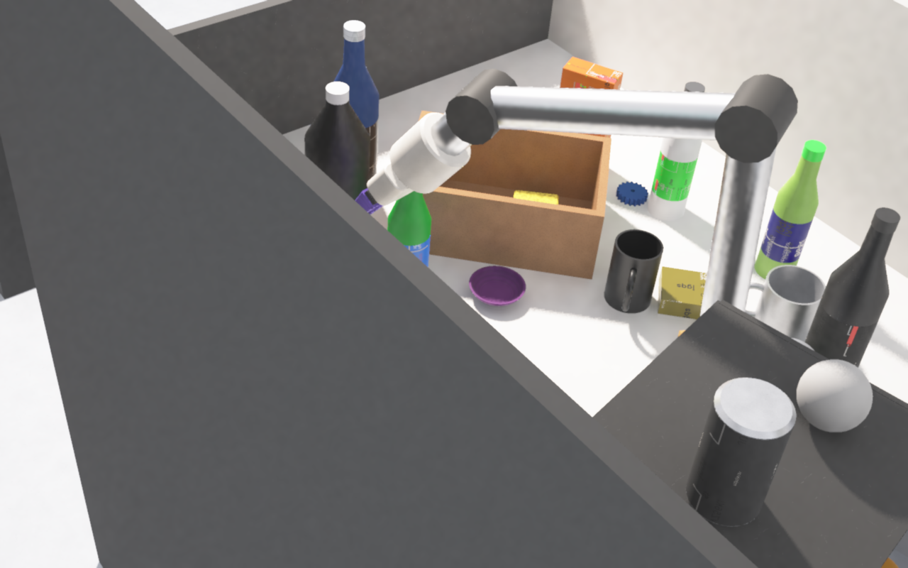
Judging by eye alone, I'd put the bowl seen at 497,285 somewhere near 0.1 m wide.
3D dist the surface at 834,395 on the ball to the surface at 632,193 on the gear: 0.88 m
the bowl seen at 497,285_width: 0.08 m
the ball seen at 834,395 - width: 0.06 m
